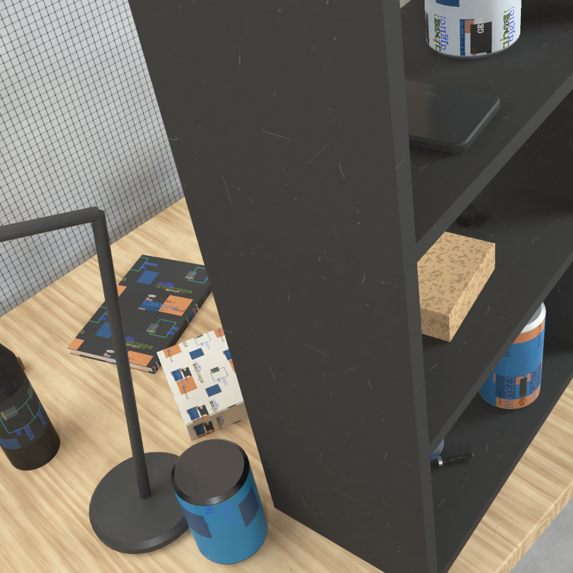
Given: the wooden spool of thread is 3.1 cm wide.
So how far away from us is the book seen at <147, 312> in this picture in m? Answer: 1.095
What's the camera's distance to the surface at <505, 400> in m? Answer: 0.871
